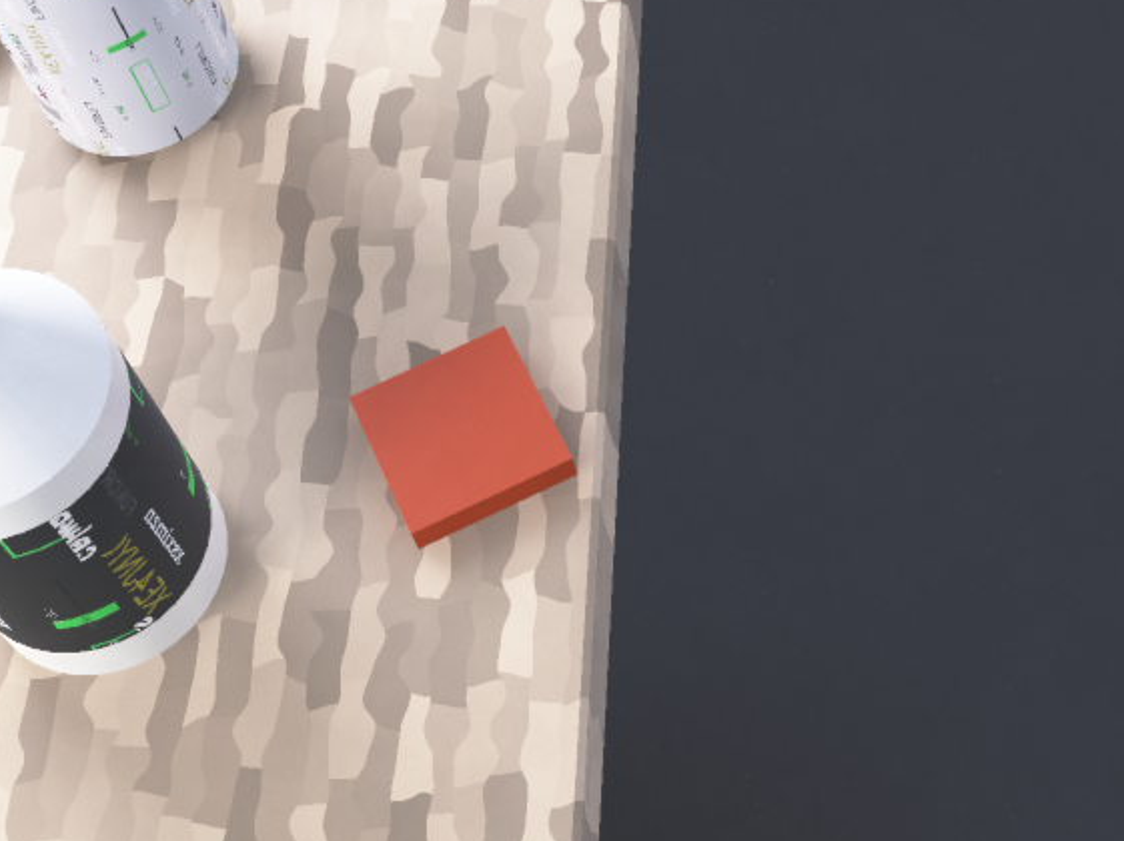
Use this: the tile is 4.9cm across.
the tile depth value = 64cm
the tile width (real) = 4.9cm
